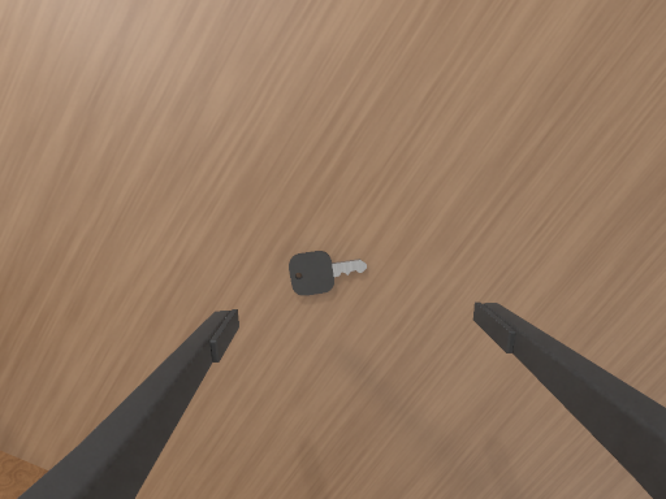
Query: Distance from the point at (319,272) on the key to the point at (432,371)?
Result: 0.094 meters
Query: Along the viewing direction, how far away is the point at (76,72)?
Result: 0.141 meters
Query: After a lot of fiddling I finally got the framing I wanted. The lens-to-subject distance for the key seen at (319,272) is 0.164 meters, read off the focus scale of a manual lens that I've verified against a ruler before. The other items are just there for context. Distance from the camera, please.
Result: 0.164 meters
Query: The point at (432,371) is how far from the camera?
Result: 0.185 meters
